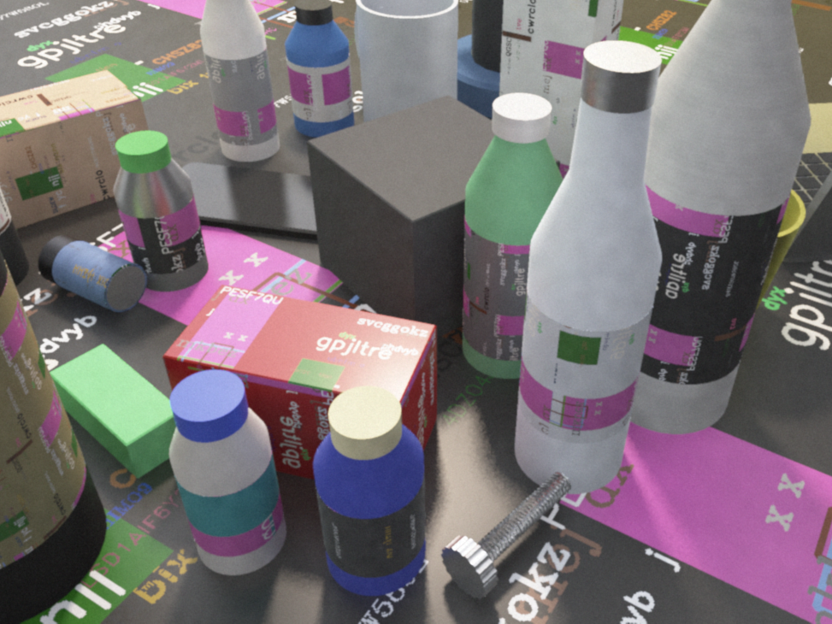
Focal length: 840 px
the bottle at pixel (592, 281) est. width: 58 millimetres
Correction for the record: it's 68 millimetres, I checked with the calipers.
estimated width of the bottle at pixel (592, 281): 68 millimetres
